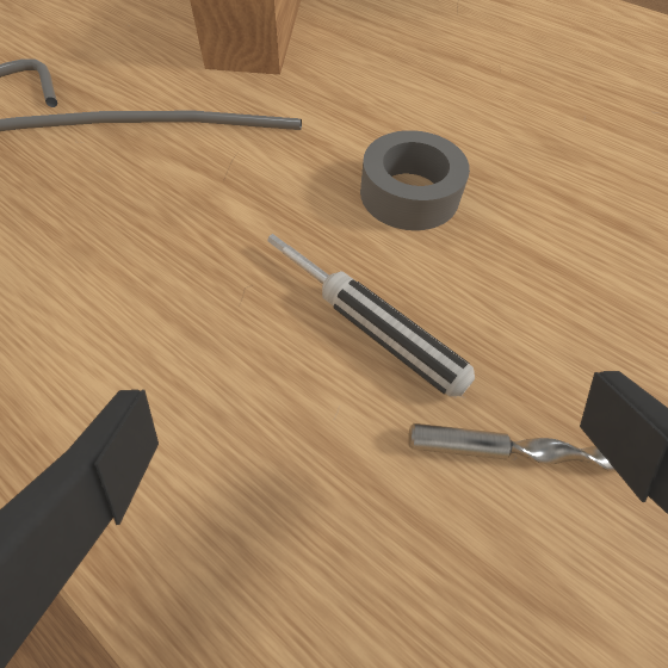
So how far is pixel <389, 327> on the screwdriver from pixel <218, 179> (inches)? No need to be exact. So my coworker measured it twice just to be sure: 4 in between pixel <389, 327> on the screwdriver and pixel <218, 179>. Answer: 4 in.
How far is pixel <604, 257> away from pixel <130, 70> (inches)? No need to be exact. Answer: ~9 in.
